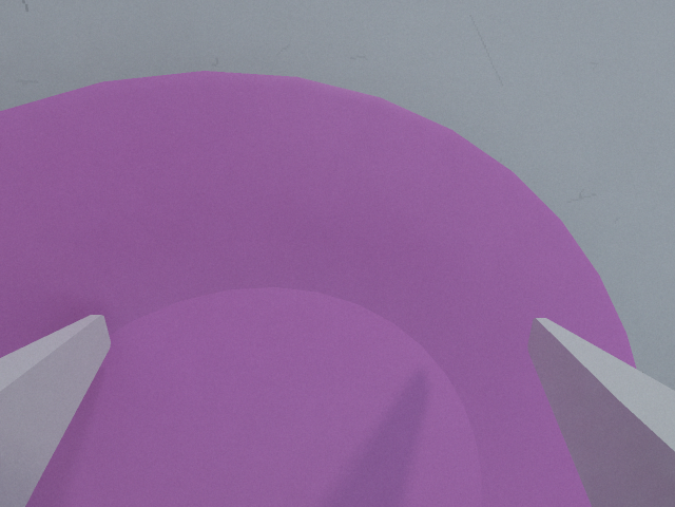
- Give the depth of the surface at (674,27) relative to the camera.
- Around 16.1 cm.
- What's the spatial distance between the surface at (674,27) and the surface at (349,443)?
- Around 17.5 cm.
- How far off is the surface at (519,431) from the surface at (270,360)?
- Around 8 cm.
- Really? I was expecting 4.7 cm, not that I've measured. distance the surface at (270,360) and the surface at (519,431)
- Around 8 cm.
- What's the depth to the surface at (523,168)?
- Around 14.8 cm.
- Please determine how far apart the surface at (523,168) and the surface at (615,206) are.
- Around 3.8 cm.
